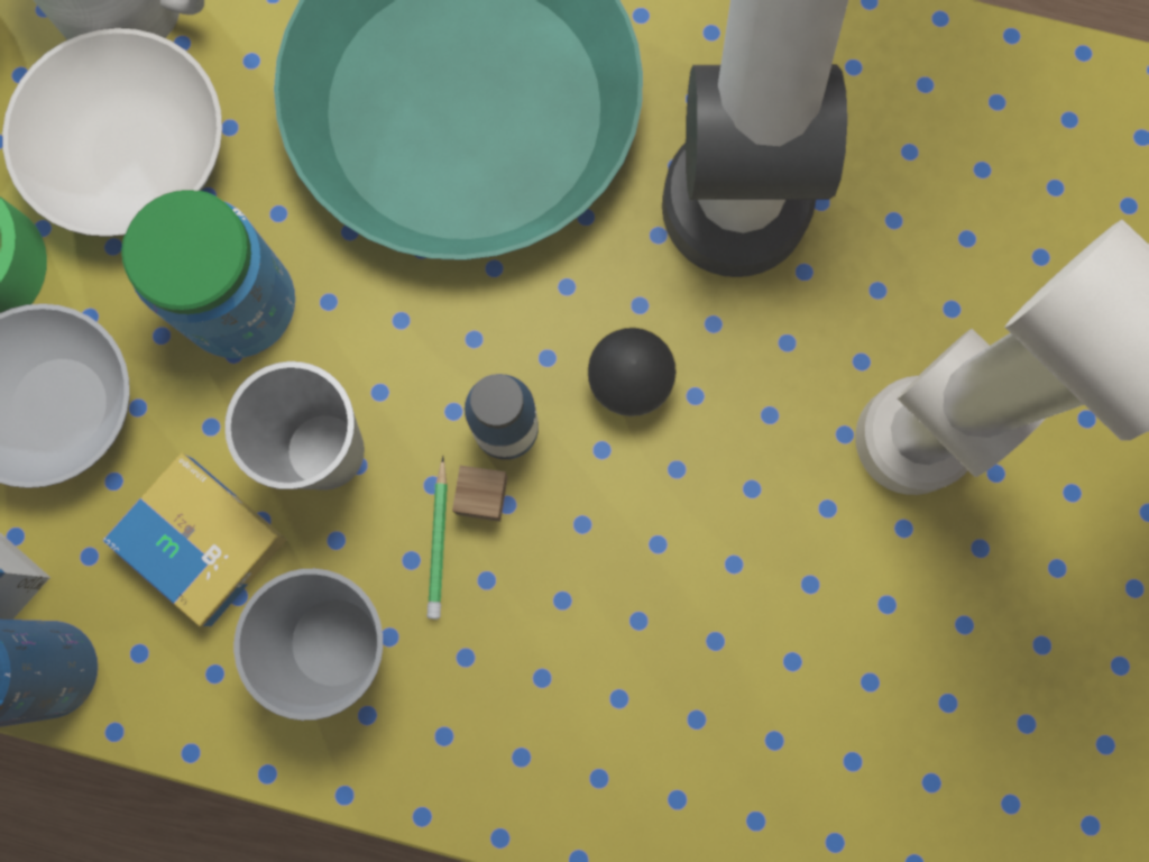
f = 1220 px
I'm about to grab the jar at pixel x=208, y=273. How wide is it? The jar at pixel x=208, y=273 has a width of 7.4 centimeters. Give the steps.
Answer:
True span = 7.4 cm (as stated)
There's nothing to calculate: the width is 7.4 cm.
